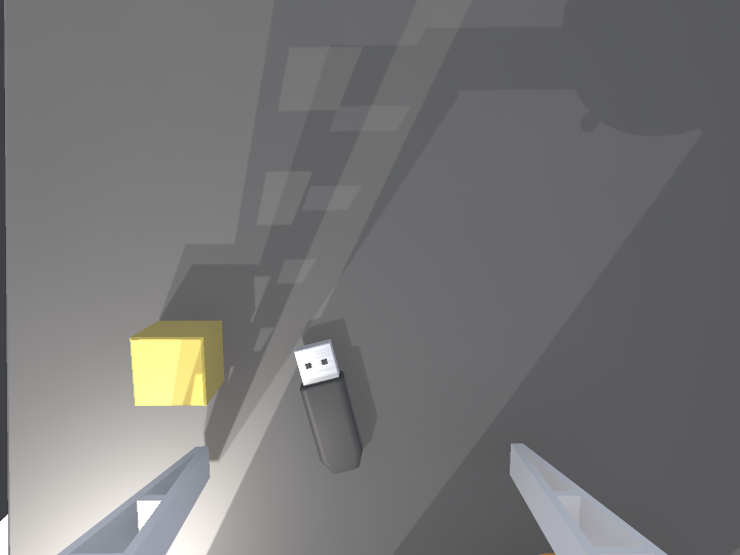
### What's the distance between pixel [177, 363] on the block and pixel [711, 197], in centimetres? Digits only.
17.7

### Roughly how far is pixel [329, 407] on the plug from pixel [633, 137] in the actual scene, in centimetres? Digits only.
13.1

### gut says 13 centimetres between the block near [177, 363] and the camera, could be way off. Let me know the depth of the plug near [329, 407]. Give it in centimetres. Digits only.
15.1

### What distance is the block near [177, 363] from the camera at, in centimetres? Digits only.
13.5

